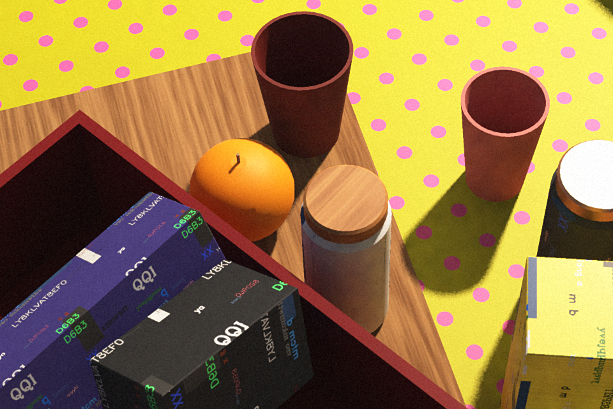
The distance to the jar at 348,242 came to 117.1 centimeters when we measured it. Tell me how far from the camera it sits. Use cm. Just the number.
117.1

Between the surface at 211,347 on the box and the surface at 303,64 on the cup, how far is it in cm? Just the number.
44.1

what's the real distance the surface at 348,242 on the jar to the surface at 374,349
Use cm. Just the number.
9.2

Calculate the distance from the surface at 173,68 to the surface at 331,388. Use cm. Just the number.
41.6

